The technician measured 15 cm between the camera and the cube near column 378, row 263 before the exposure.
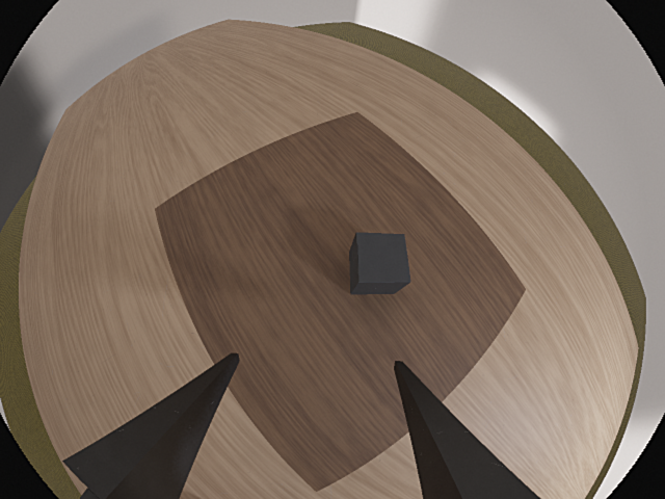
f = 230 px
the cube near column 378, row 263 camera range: 15 cm
